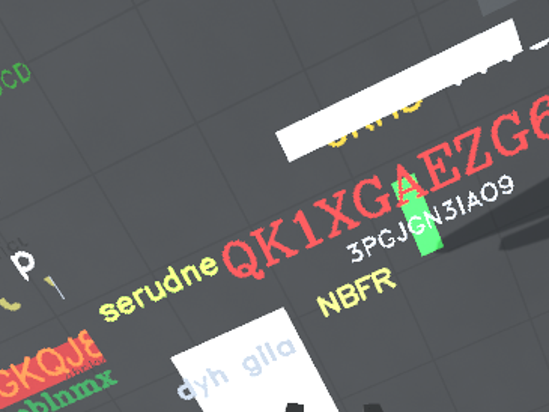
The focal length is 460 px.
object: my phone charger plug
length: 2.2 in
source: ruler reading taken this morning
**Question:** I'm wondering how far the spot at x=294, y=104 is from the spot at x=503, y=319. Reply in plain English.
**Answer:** The segment joining the spot at x=503, y=319 and the spot at x=294, y=104 has a length of 4.7 in.

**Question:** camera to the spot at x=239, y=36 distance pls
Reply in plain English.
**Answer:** Relative to the camera, the spot at x=239, y=36 sits at a depth of 6.2 in.

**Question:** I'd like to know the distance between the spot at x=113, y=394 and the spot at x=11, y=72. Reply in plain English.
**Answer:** The spot at x=113, y=394 and the spot at x=11, y=72 are 5.1 in apart.

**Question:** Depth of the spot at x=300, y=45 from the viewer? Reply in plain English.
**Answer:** Seen from the camera, the spot at x=300, y=45 lies at a depth of 6.2 in.

